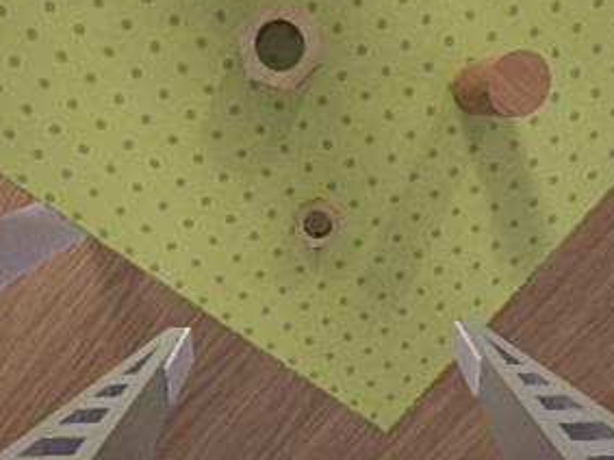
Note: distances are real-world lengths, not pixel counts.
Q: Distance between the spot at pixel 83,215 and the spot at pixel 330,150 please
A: Approximately 3.8 inches
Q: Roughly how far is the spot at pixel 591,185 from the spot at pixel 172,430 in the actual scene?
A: Approximately 47.5 inches
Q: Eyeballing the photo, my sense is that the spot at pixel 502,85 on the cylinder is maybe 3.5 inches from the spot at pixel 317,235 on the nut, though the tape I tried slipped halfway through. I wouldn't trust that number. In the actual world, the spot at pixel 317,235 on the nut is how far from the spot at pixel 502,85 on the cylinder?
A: Approximately 3.2 inches
